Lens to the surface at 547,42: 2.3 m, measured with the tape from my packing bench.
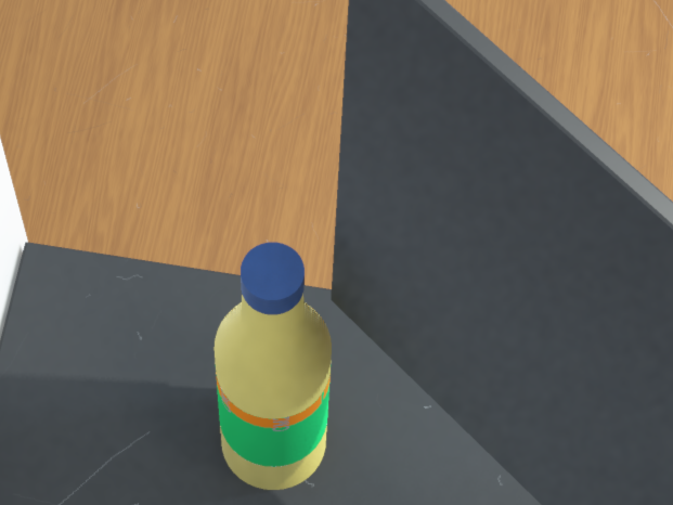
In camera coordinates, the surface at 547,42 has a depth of 2.3 m.
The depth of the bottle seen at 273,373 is 1.139 m.
